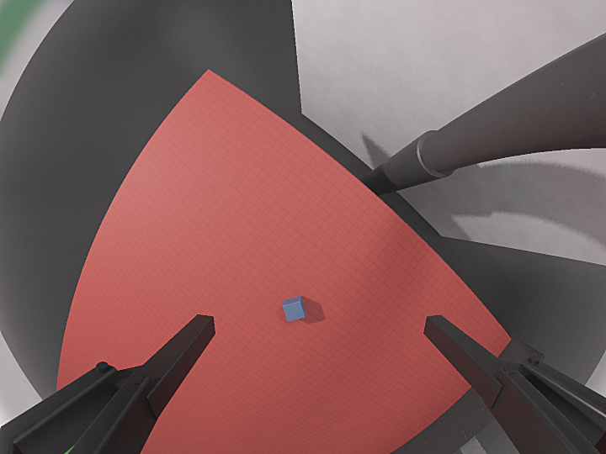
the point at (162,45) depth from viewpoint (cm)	113.3
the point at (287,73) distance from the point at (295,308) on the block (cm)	121.5
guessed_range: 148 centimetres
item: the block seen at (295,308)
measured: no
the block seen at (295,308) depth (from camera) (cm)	38.4
